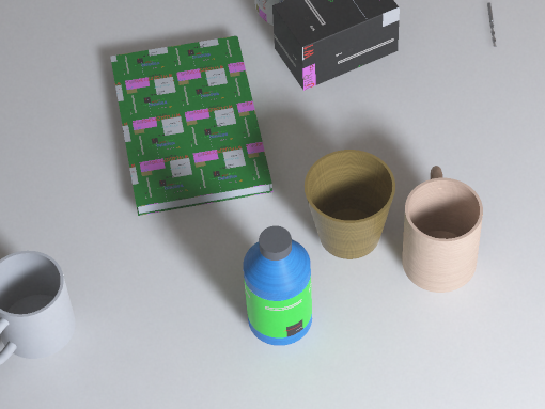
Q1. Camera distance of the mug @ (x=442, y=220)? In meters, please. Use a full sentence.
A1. Along the camera's viewing axis, the mug @ (x=442, y=220) is 1.6 m out.

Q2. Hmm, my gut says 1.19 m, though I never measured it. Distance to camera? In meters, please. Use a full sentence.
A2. The camera is separated from the mug @ (x=442, y=220) by 1.6 m.

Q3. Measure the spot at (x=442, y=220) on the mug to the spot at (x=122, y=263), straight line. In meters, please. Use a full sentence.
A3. The direct distance between the spot at (x=442, y=220) on the mug and the spot at (x=122, y=263) works out to 0.33 m.

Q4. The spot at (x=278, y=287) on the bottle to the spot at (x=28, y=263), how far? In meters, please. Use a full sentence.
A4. Between the spot at (x=278, y=287) on the bottle and the spot at (x=28, y=263), the distance is 0.25 m.

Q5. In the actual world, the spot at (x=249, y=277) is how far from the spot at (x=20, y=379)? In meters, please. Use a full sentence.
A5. Measured point to point, the spot at (x=249, y=277) and the spot at (x=20, y=379) are 0.25 m apart.

